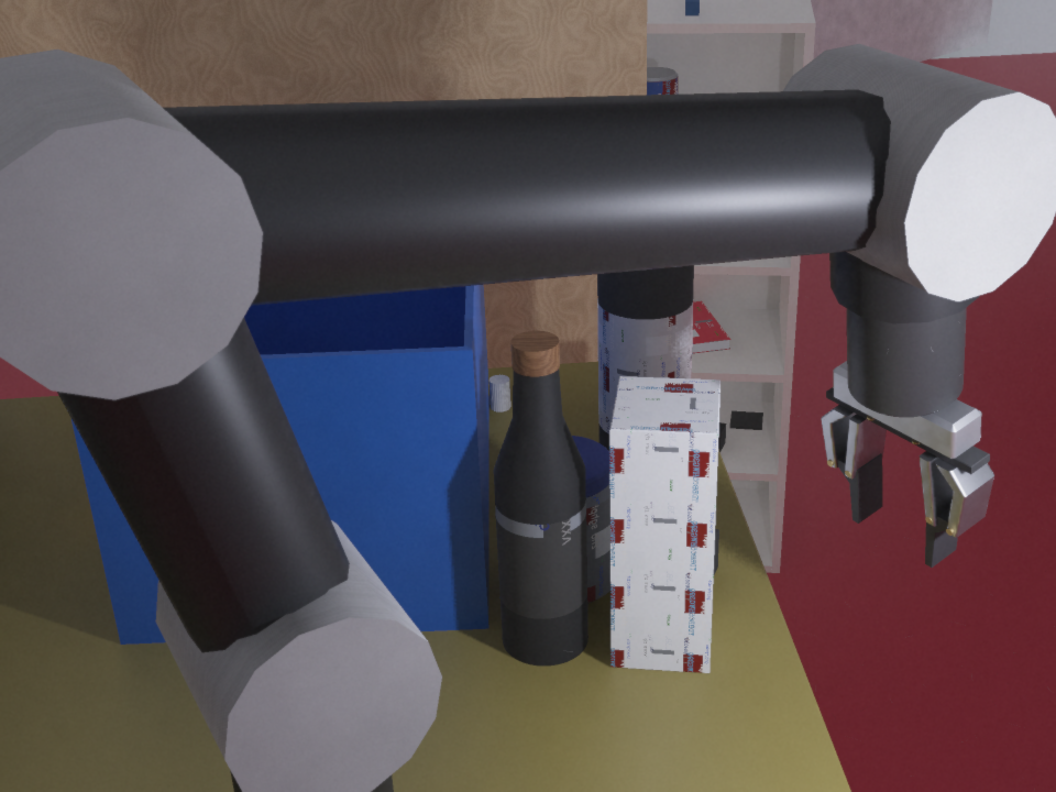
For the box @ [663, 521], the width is 0.065 metres.
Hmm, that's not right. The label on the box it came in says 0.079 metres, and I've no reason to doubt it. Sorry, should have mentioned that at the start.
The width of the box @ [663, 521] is 0.079 metres.
